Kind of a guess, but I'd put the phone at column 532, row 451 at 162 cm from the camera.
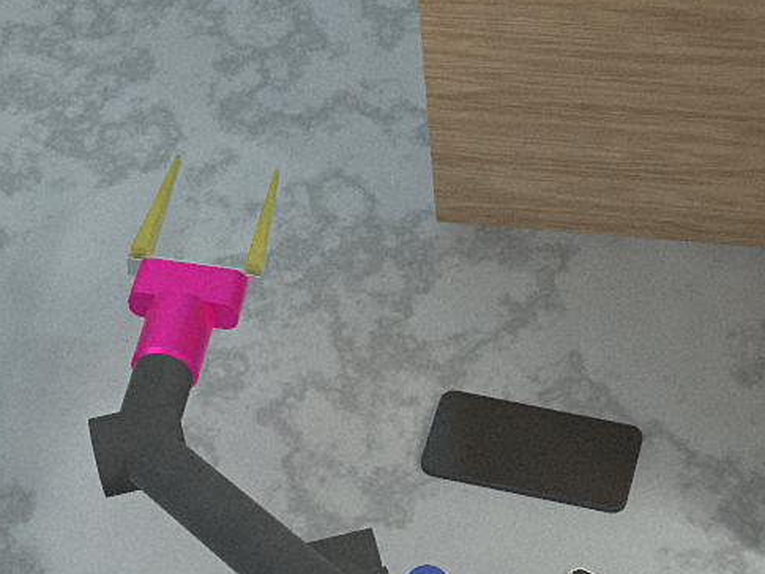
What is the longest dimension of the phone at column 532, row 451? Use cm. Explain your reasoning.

Depth ≈ 170.2 cm
Endpoints: (430, 430), (632, 471)
Size in pixels = sqrt((632 - 430)^2 + (471 - 430)^2) = 206 px
Focal length ≈ 2270 px
Physical size = depth * size in pixels / focal length = 170.2 * 206 / 2270 = 15.4 cm
